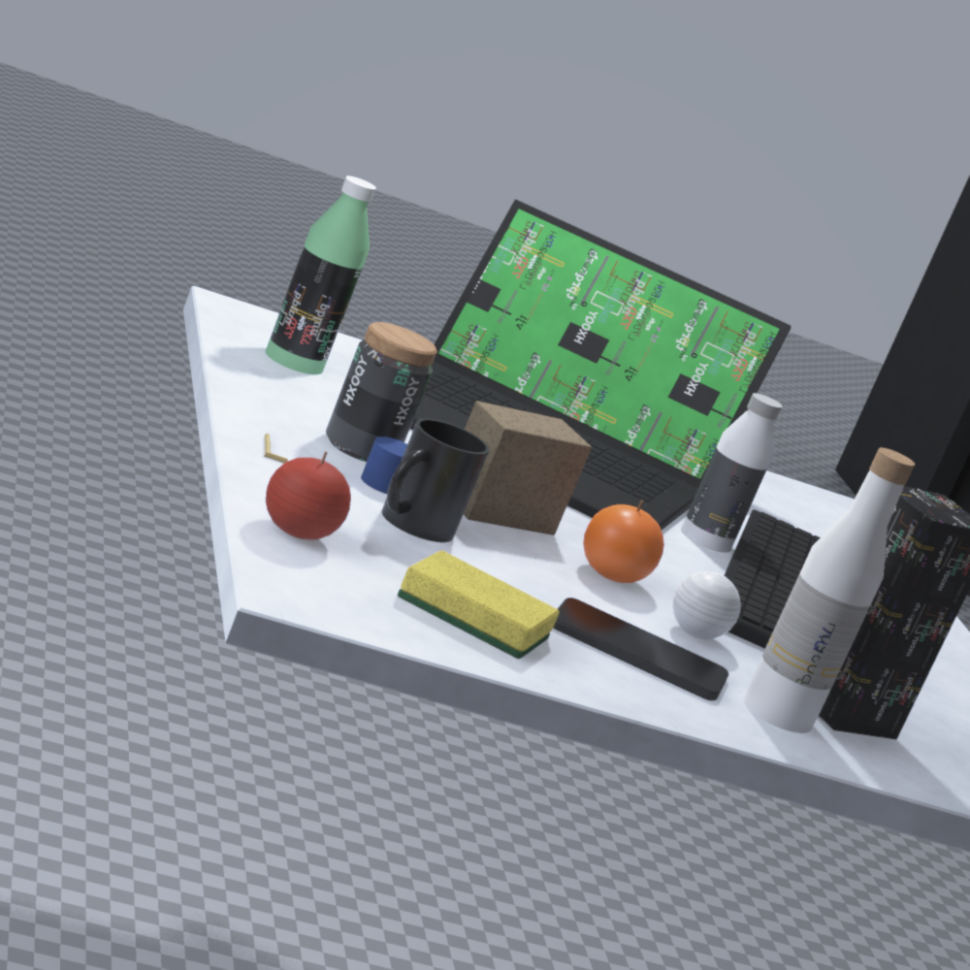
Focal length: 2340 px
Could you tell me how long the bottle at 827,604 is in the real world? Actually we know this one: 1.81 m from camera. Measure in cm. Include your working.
Distance ≈ 181.0 cm (from the question)
Opposite edges: (772, 724), (898, 453)
Size in the image = √((898 - 772)² + (724 - 453)²) = 299 px
Physical size = distance · size in the image / focal length = 181.0 · 299 / 2340 = 23.1 cm
